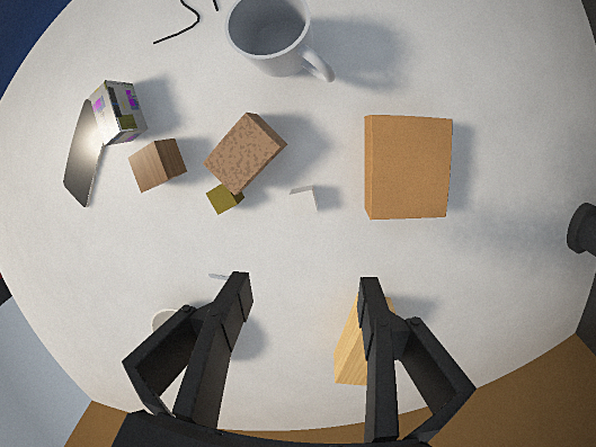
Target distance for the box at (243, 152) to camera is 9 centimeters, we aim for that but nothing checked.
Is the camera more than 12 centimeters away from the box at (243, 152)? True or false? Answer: True.
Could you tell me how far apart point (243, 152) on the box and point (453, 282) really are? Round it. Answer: It's about 31 centimeters.
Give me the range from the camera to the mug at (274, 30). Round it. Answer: 22 centimeters or so.
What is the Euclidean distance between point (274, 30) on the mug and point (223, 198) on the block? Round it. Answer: I'd say 19 centimeters.
